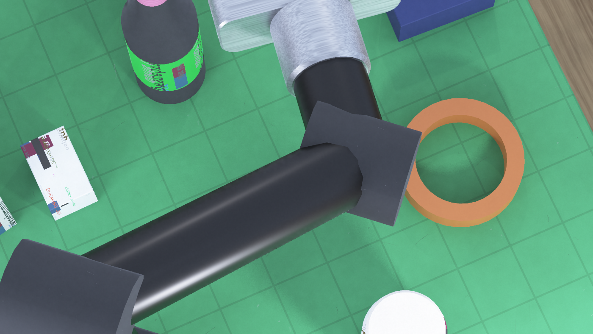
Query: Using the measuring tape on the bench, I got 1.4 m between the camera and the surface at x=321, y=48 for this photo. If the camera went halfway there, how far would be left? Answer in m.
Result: 0.7 m.
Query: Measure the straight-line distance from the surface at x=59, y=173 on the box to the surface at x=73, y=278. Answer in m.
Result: ~0.48 m.
